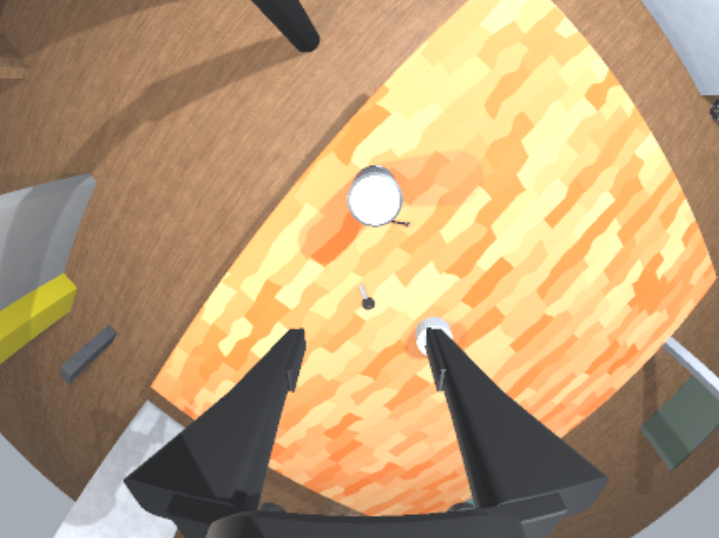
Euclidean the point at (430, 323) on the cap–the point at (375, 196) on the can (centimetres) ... 27
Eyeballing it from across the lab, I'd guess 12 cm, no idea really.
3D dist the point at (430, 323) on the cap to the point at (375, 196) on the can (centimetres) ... 27
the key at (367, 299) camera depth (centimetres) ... 59
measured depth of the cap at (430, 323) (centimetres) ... 58
